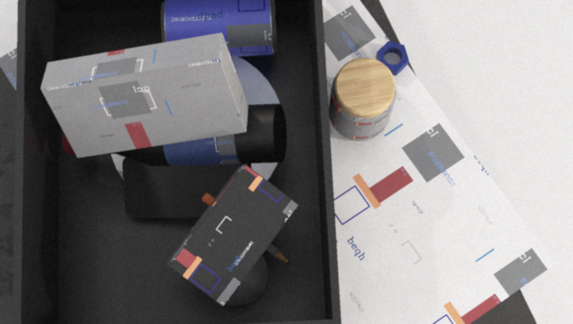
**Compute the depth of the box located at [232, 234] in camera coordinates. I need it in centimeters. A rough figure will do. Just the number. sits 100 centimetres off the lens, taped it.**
100

